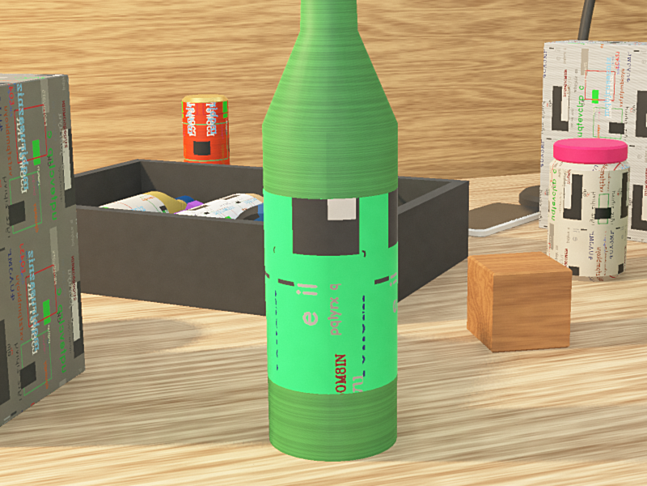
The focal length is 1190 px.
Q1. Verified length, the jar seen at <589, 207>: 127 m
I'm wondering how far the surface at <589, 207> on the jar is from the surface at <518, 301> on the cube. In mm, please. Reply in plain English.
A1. Just about 217 mm.

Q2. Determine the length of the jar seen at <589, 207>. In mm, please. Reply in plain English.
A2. It looks closer to 127 mm, so I'd double-check that 127 m.

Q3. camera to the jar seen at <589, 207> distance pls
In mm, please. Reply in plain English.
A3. 1035 mm.

